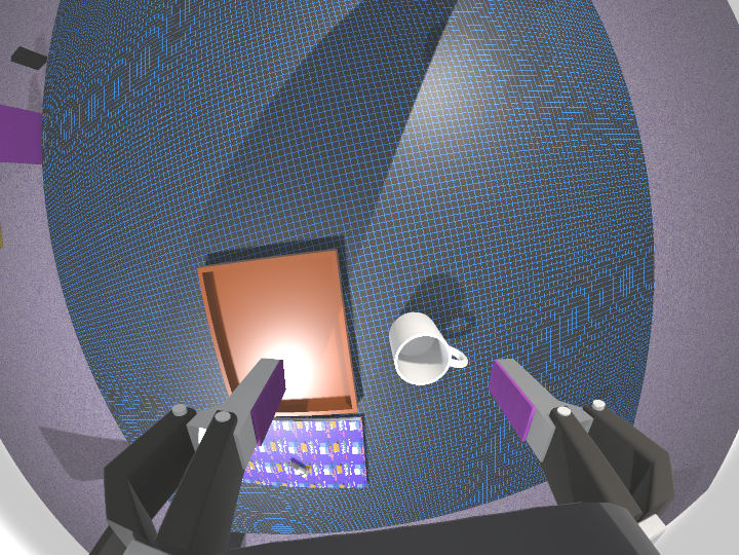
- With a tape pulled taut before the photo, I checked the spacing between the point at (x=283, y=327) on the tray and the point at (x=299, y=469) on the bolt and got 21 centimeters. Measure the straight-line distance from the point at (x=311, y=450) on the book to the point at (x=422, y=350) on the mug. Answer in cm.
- It comes to 20.5 centimeters.
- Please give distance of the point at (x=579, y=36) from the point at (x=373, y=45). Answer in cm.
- I get 30.4 centimeters.
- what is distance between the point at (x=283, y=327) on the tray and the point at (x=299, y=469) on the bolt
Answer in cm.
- From what you told me, 21 centimeters.
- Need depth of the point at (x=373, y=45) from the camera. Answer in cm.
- 28.7 centimeters.
